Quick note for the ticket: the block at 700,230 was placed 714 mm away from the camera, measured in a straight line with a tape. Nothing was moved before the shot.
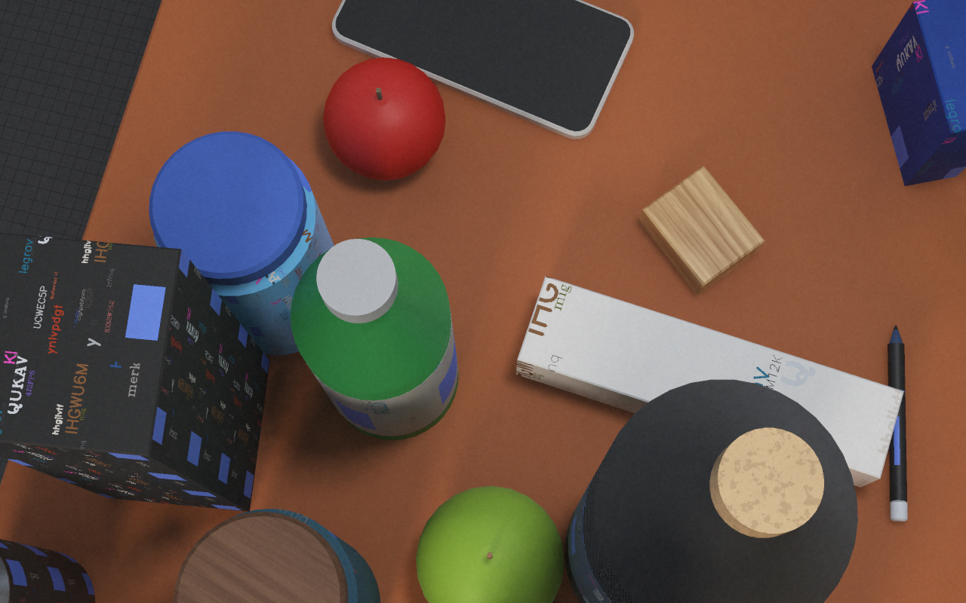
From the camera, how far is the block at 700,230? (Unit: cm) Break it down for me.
Depth ≈ 71.4 cm (given)
No estimate is needed, so the answer is 71.4 cm.
